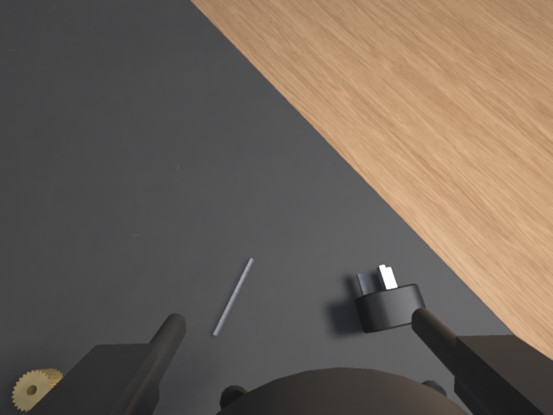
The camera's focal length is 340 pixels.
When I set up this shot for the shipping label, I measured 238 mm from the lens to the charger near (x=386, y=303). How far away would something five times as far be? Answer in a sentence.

That comes to 1190 mm.

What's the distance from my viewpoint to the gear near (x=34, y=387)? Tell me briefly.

Depth: 236 mm.

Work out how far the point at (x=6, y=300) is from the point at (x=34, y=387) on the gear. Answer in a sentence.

I get 74 mm.

